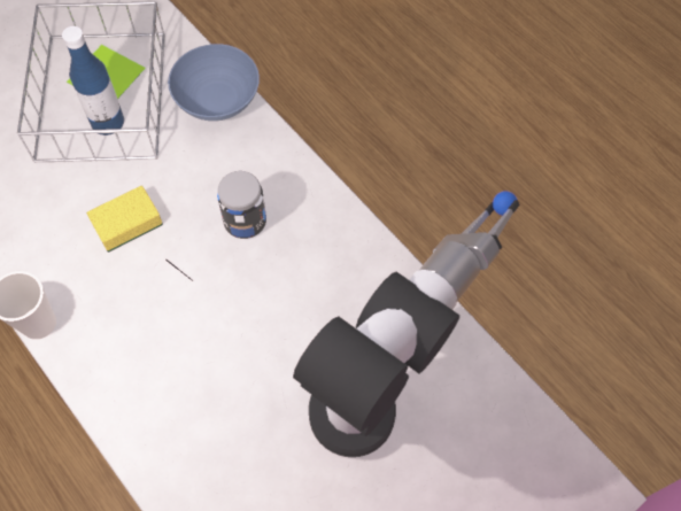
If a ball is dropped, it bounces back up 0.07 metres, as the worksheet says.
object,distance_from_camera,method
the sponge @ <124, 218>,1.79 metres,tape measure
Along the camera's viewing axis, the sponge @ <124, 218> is 1.79 metres out.
